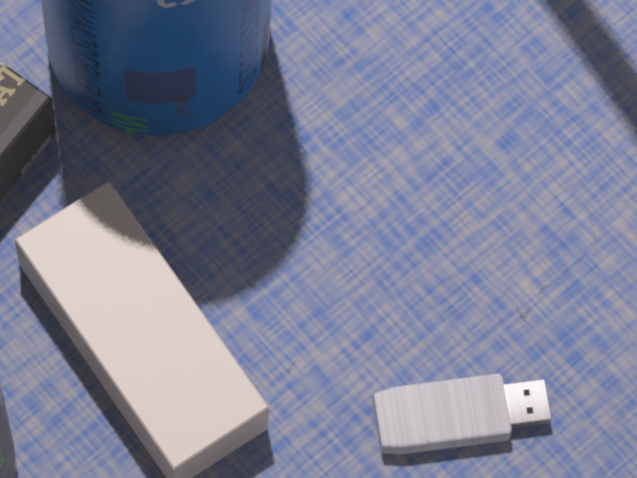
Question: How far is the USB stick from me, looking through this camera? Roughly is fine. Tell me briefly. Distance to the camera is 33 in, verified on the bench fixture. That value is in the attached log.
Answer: 33 in from the camera.

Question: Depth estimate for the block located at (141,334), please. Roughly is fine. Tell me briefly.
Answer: It's 33 in away.

